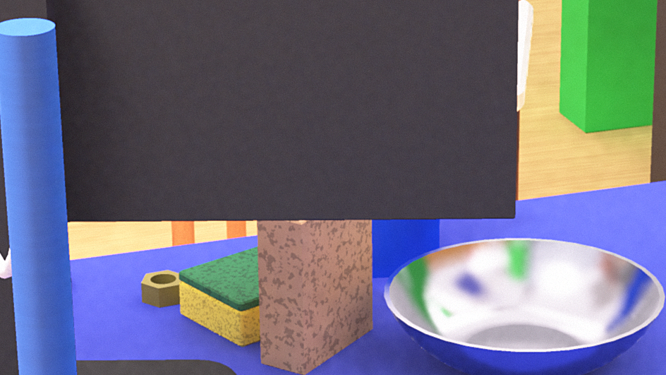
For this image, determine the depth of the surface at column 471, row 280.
I'd say 1.342 m.

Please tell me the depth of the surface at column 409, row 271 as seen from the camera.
Roughly 1.317 m from the viewpoint.

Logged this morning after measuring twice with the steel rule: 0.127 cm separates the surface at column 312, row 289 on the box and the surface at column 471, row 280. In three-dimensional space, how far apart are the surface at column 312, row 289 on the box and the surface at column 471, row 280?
Roughly 0.127 m. The 0.127 cm figure must have the wrong number or unit.

